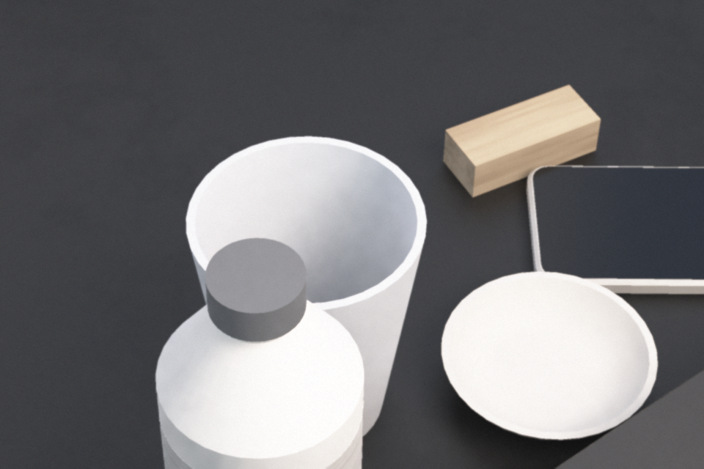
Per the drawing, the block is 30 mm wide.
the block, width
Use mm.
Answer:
30 mm.
